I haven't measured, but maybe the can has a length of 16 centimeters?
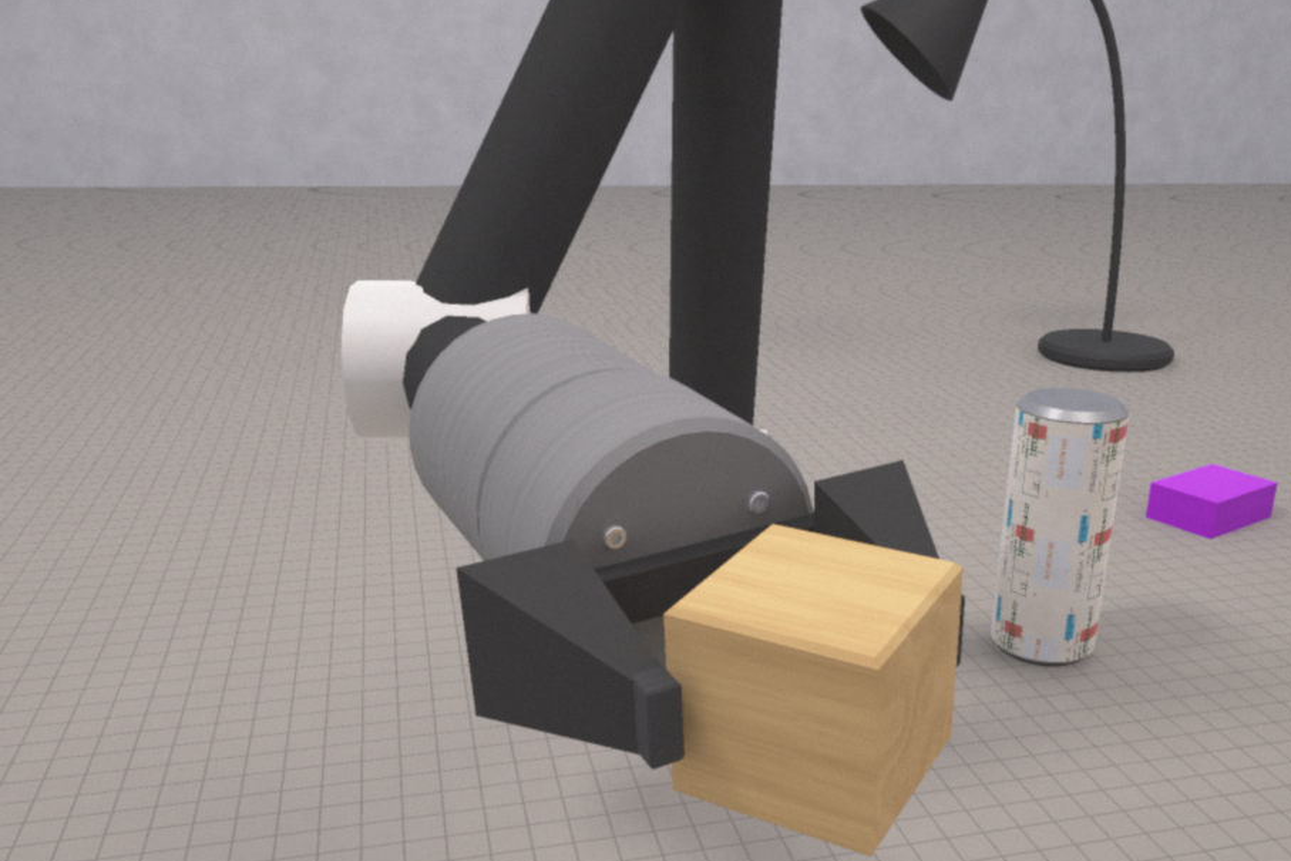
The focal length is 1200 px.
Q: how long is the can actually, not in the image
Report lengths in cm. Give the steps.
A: Depth ≈ 59.7 cm
Opposite edges: (1040, 665), (1075, 389)
Apparent size = √((1075 - 1040)² + (665 - 389)²) = 278 px
True size = depth · apparent size / focal length = 59.7 · 278 / 1200 = 13.8 cm
